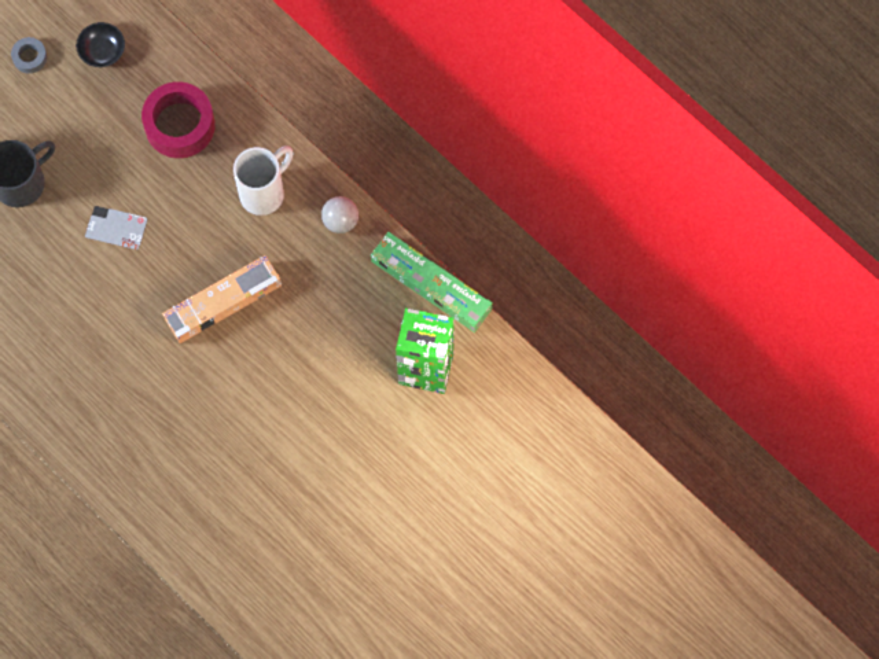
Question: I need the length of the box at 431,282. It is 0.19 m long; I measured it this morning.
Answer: 0.19 m

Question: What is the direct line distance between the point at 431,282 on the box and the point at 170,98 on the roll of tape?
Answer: 0.49 m

